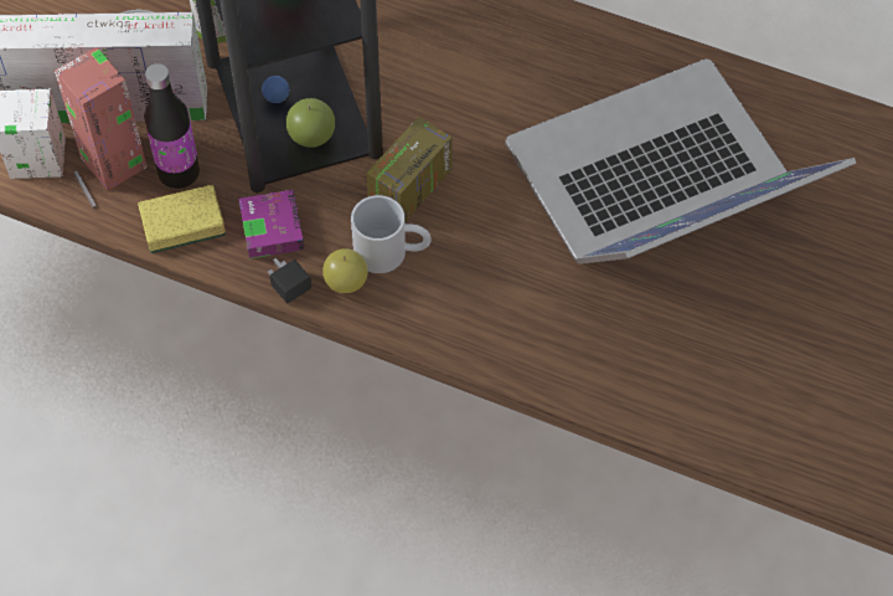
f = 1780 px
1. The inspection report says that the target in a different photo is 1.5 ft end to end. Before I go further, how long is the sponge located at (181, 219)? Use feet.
0.3 ft
